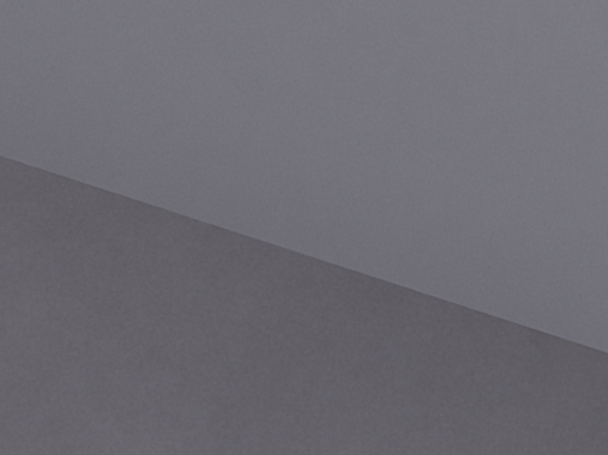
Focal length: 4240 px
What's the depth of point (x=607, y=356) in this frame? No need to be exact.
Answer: Its depth is about 27 inches.
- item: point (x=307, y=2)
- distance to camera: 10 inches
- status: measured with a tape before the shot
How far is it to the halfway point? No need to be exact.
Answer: It works out to 5 inches.
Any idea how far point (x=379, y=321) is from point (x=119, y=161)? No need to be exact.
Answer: Straight line: 17 inches.
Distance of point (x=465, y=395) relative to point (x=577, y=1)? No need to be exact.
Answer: 18 inches
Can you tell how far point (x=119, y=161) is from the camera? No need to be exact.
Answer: It's 11 inches away.
